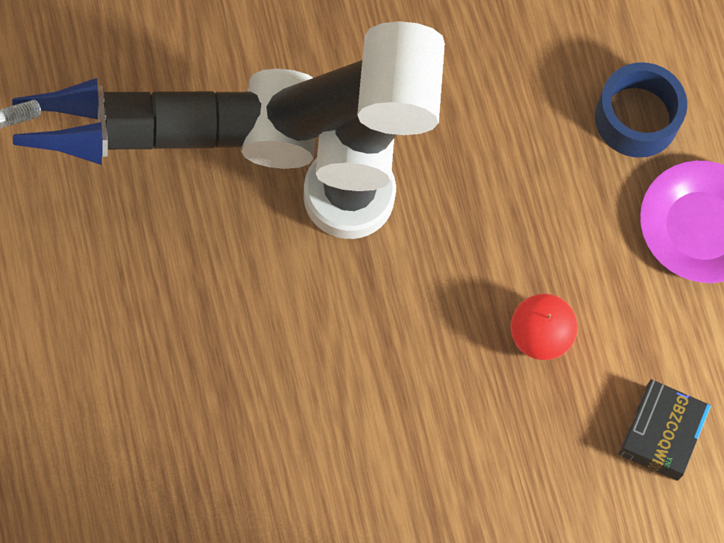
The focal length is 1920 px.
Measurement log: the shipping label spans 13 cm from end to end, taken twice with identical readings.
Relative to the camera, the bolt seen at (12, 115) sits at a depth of 202 cm.
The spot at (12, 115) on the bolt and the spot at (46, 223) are 15 cm apart.
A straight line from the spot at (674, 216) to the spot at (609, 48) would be 22 cm long.
